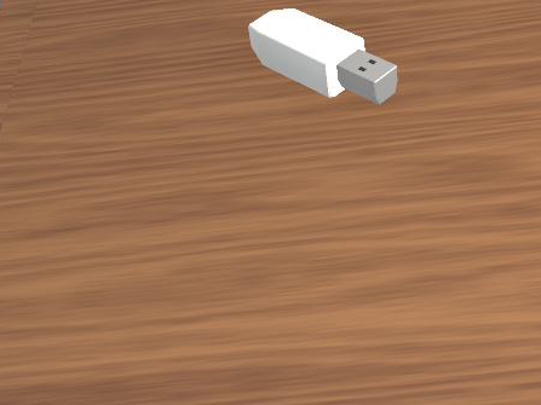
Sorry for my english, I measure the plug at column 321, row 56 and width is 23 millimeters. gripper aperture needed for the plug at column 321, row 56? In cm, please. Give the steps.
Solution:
True size ≈ 2.3 cm (your figure)
There's nothing to calculate: the width is 2.3 cm.
